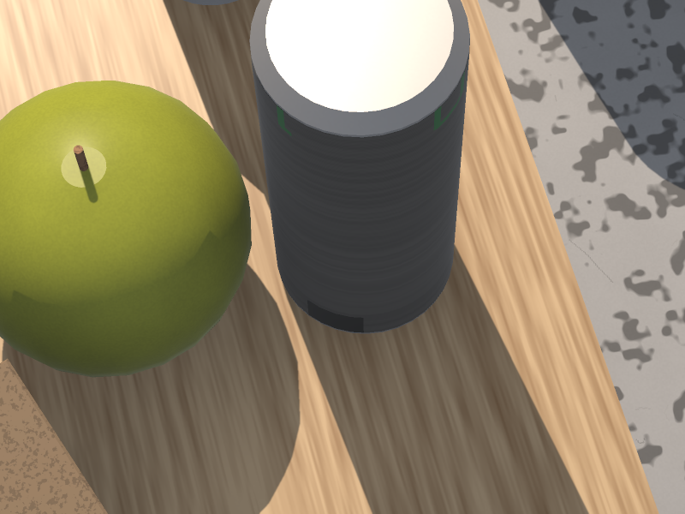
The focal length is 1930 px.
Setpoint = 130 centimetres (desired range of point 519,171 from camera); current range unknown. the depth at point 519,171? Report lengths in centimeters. 59.3
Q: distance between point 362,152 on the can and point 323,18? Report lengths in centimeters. 3.3
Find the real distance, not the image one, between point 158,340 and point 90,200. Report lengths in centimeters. 4.4
